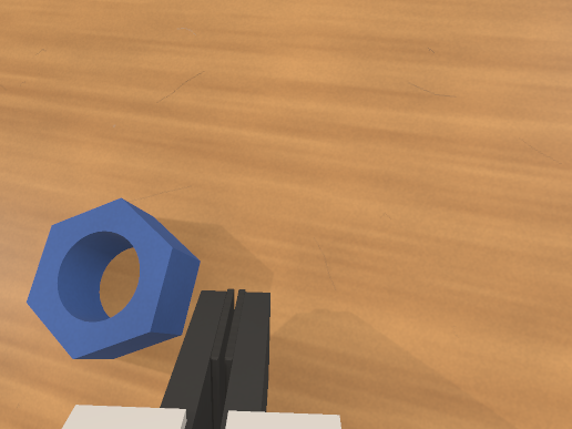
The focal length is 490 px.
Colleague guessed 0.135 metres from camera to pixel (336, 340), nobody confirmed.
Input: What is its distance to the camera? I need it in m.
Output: 0.111
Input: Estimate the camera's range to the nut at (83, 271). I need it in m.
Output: 0.119
